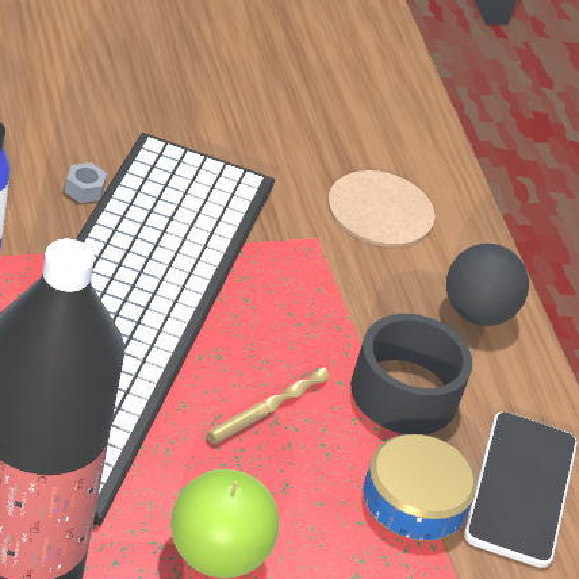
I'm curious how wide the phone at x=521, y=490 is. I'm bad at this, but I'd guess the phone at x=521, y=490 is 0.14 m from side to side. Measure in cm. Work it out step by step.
Distance from the camera ≈ 149.8 cm
Edge pixels: (479, 478), (564, 500)
Size in the image = sqrt((564 - 479)^2 + (500 - 478)^2) = 88 px
Focal length ≈ 1880 px
True size = distance from the camera * size in the image / focal length = 149.8 * 88 / 1880 = 7.0 cm
